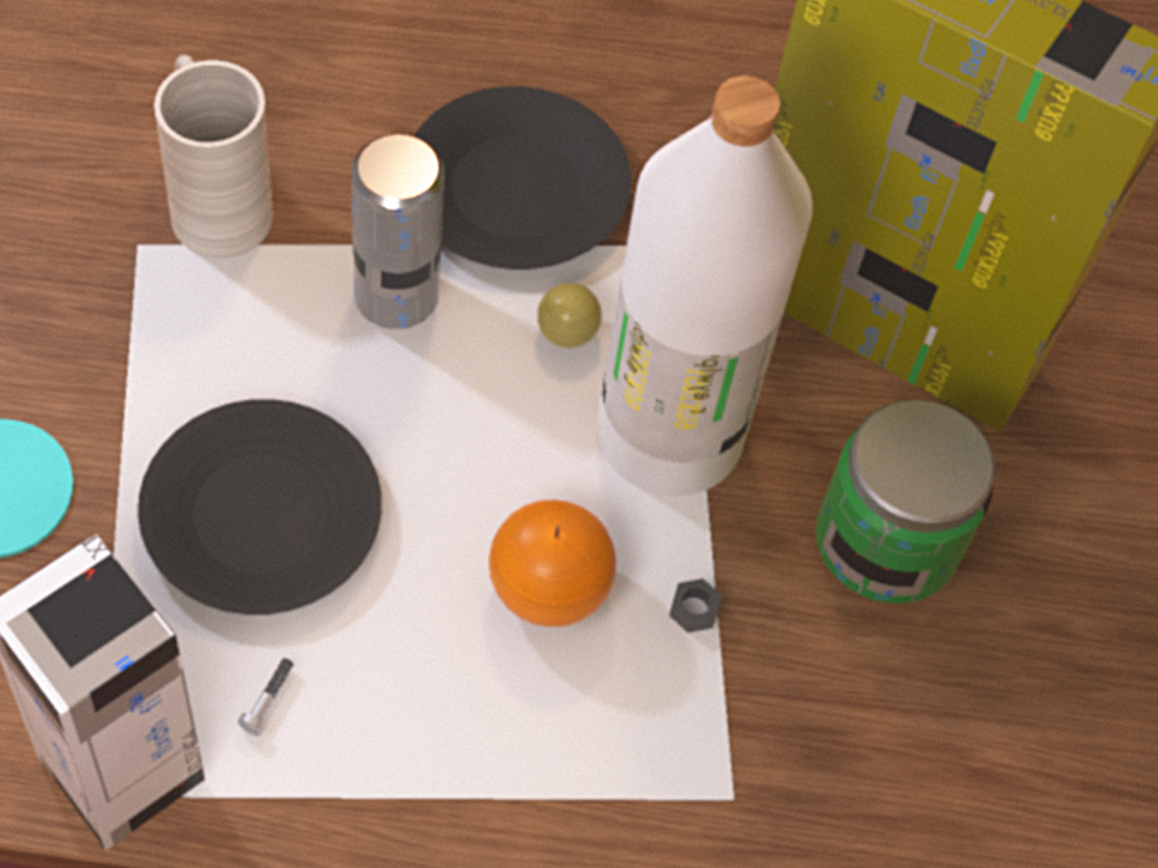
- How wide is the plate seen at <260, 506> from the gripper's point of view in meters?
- about 0.141m
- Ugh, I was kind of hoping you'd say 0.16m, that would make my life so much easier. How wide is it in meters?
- about 0.141m
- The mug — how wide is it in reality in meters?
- about 0.062m
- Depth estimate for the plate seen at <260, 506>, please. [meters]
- about 1.223m
